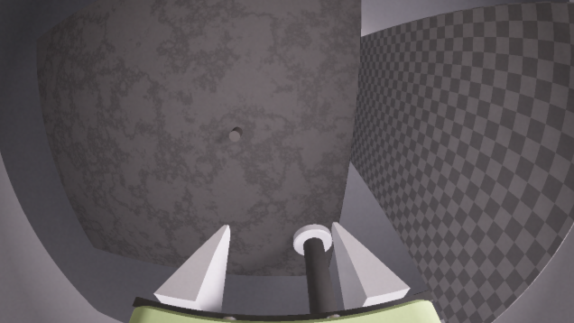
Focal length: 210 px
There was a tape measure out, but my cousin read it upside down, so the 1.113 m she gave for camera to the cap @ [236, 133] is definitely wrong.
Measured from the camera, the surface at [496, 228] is 0.271 m away.
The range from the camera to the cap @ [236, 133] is 0.344 m.
